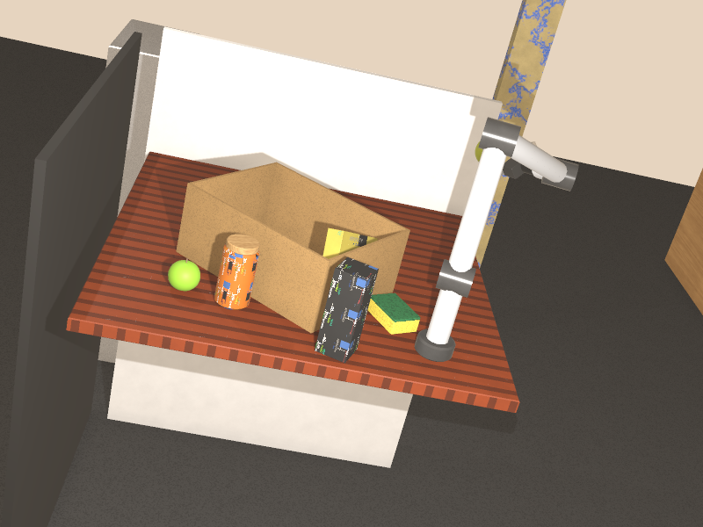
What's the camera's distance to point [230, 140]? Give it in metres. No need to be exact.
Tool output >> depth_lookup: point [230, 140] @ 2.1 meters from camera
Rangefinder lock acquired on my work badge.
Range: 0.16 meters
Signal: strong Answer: 2.1 meters
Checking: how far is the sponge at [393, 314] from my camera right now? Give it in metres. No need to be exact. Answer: 1.6 meters
